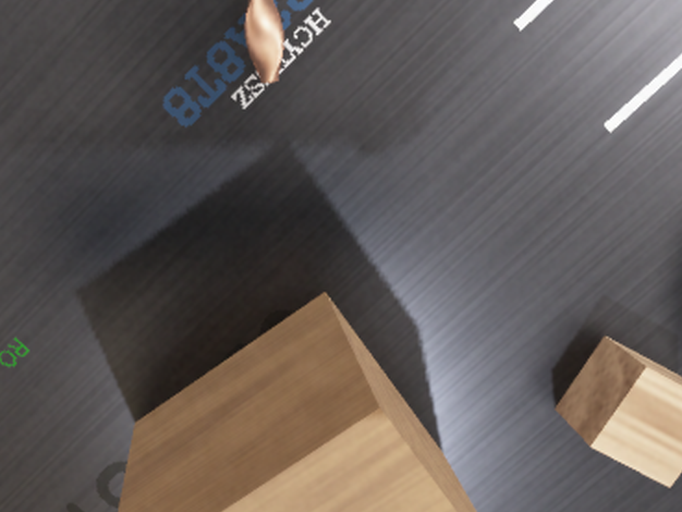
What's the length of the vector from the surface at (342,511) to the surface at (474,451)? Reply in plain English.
~94 mm
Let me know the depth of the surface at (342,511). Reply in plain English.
Approximately 165 mm.
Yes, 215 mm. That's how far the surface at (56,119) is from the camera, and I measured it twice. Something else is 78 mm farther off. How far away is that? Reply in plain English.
Going by the figure you gave, it's 293 mm.
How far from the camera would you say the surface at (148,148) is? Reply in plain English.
It's 220 mm away.
